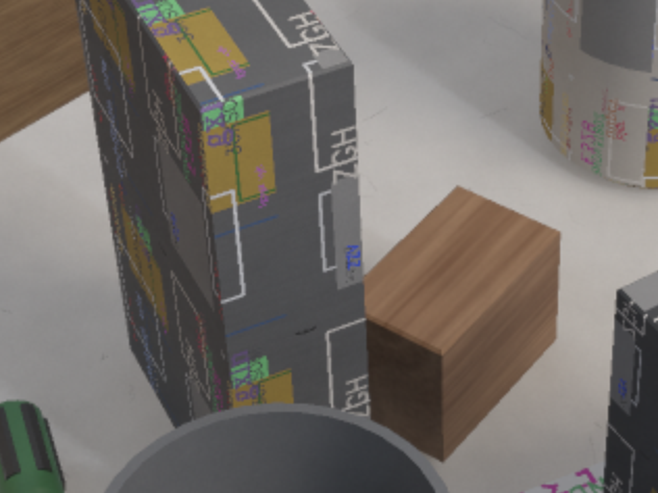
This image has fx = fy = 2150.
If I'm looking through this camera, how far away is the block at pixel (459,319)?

0.611 metres

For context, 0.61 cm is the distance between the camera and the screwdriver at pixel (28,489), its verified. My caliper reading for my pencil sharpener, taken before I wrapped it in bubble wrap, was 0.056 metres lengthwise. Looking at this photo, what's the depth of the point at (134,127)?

0.565 metres

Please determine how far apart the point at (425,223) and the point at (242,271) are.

0.12 metres

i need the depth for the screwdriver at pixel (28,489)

It looks closer to 0.609 metres, so I'd double-check that 0.61 cm.

